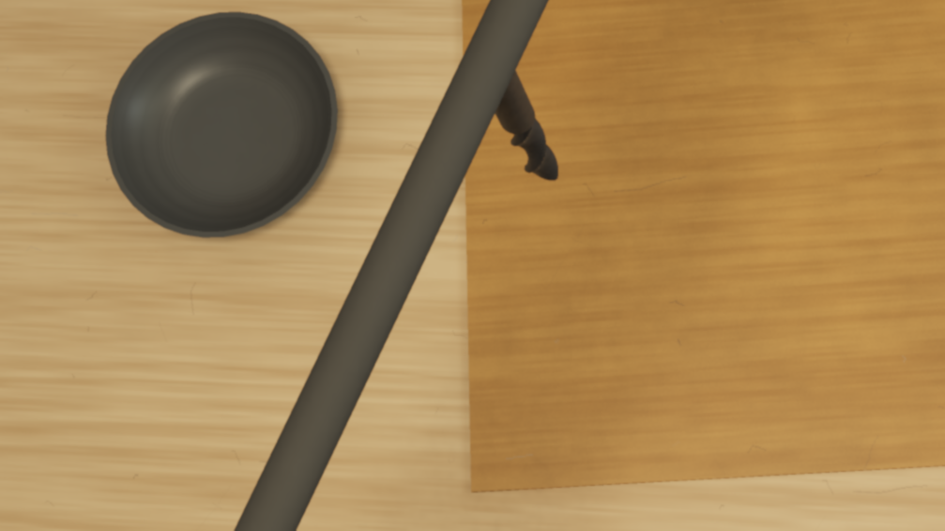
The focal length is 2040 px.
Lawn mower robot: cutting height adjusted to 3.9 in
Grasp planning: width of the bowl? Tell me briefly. About 4.6 in across.
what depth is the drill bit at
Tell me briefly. 22.8 in or so.
